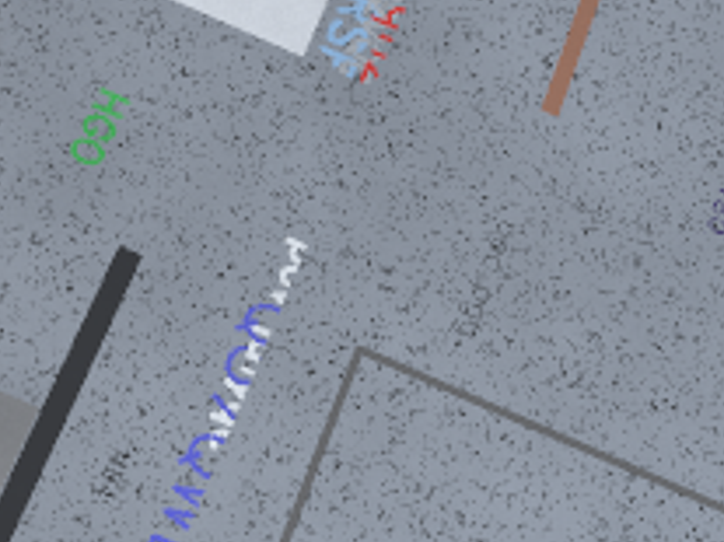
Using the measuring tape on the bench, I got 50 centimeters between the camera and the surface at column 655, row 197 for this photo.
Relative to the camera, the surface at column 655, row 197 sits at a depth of 50 centimeters.
